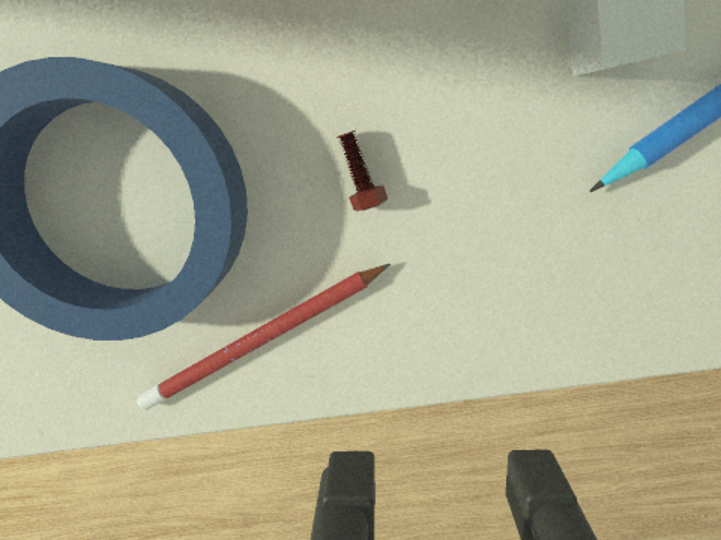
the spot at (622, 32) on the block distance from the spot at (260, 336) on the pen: 17 centimetres.
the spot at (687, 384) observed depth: 93 centimetres.
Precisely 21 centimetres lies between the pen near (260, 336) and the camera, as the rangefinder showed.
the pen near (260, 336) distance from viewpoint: 21 centimetres.
